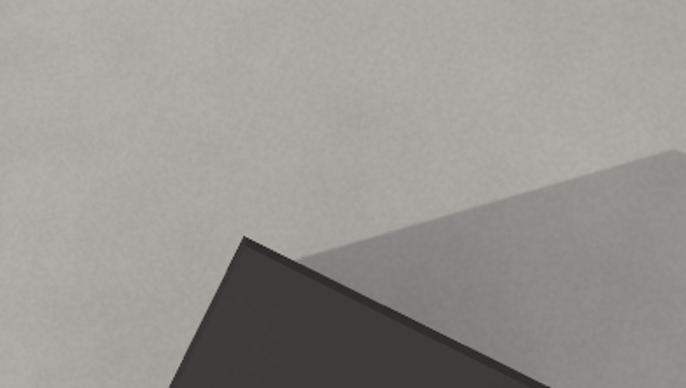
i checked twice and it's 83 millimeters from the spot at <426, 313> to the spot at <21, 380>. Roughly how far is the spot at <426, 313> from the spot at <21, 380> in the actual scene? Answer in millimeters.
83 millimeters
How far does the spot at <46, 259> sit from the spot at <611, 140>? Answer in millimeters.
116 millimeters
